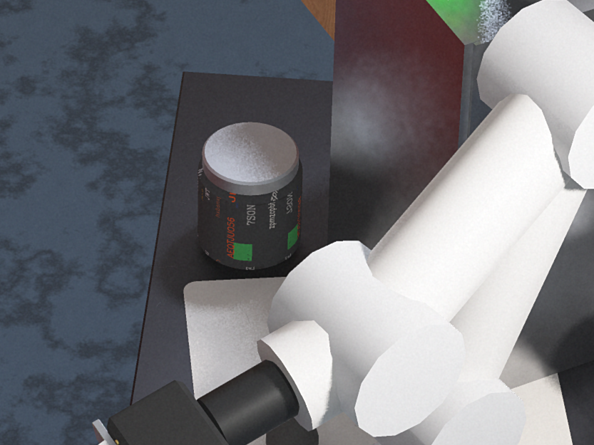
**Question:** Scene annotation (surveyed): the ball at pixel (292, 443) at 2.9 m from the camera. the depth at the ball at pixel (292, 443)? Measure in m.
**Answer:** 2.9

